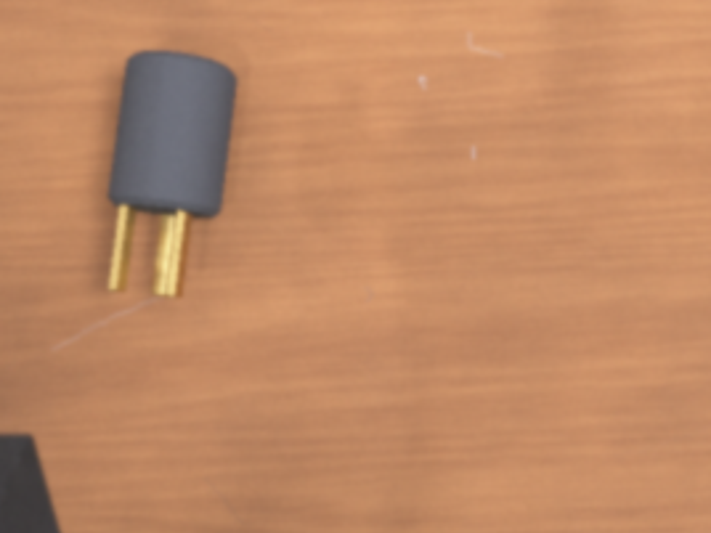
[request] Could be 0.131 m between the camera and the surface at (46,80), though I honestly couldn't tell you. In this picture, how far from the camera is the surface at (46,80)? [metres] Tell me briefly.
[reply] Around 0.268 m.
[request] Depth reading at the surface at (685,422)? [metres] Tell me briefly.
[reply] Estimated at 0.243 m.
